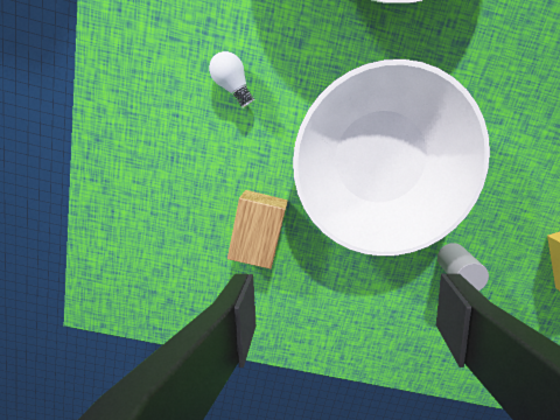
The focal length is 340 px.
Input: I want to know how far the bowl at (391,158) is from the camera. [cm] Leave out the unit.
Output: 24.9
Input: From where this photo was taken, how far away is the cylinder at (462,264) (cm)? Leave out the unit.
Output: 23.5
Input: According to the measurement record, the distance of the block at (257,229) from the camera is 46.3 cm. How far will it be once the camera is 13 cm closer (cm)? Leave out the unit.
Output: 33.3
